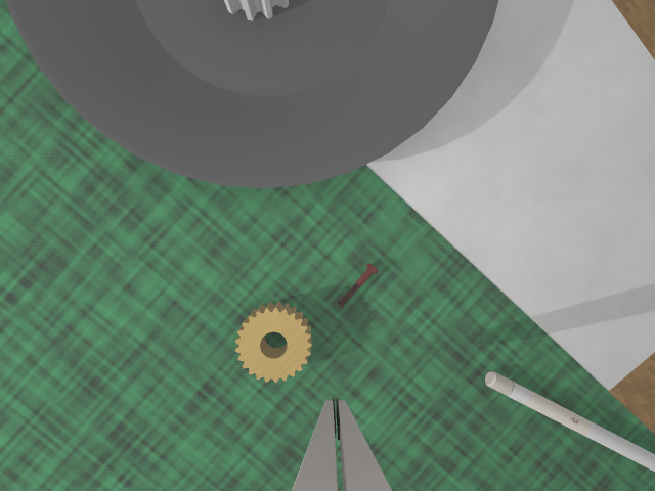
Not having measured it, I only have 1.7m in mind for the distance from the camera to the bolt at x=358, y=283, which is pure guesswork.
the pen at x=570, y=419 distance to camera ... 0.185m.
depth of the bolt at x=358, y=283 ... 0.18m.
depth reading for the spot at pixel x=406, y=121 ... 0.163m.
